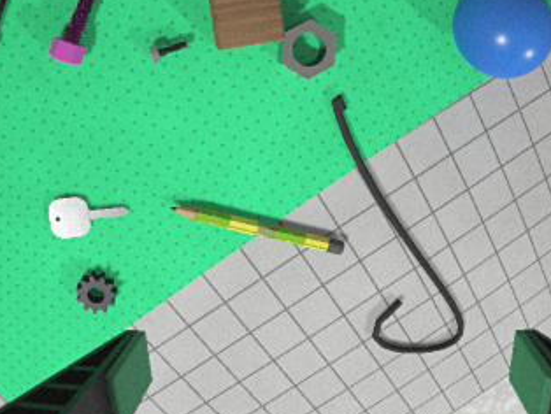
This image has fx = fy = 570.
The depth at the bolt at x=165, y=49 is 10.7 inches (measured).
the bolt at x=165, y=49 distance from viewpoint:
10.7 inches.
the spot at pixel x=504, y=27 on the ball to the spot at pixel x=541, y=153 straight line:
4.6 inches.
